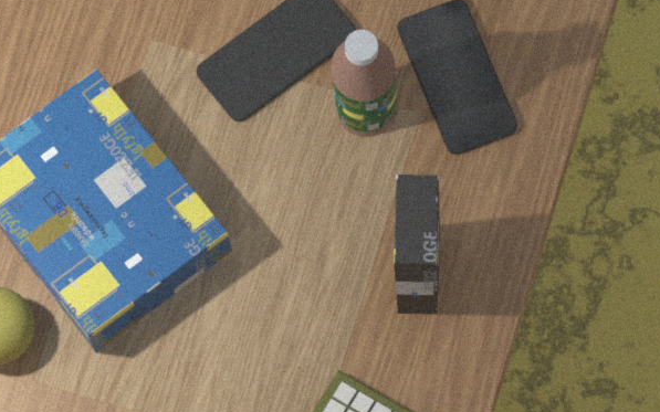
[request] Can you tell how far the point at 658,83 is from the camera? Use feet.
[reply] Roughly 11.9 feet
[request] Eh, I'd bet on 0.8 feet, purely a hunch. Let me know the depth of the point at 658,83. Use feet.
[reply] Roughly 11.9 feet
